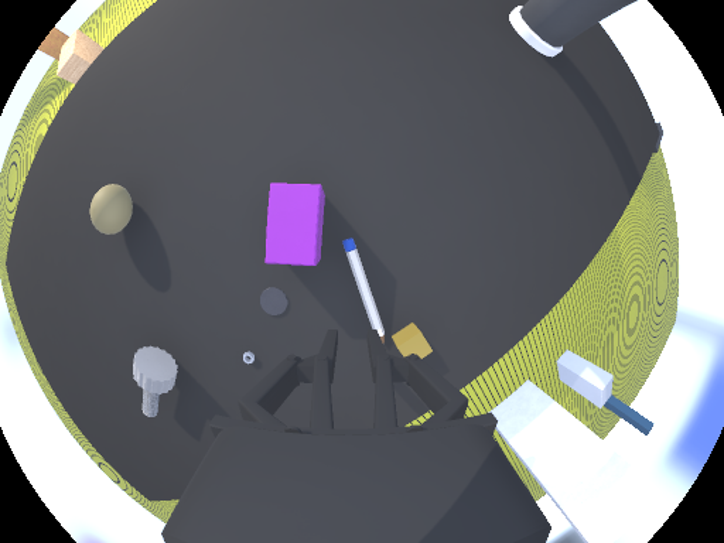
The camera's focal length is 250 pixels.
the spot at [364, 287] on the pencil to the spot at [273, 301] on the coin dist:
0.075 metres
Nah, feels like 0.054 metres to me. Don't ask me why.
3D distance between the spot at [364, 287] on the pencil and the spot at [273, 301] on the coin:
0.075 metres
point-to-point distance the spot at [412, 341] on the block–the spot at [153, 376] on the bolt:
0.234 metres
